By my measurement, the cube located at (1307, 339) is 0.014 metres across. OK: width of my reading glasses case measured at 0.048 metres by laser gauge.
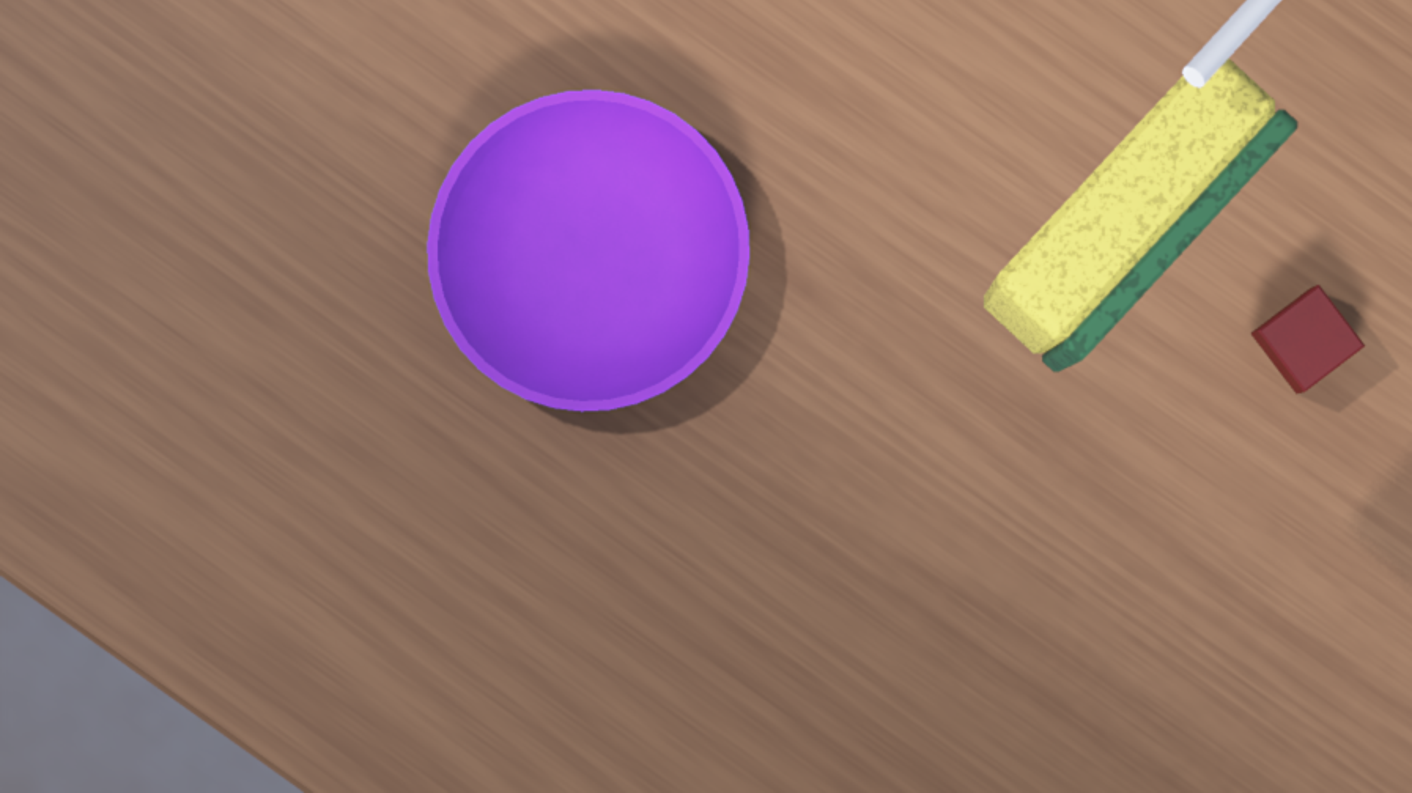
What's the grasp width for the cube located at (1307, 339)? 0.014 metres
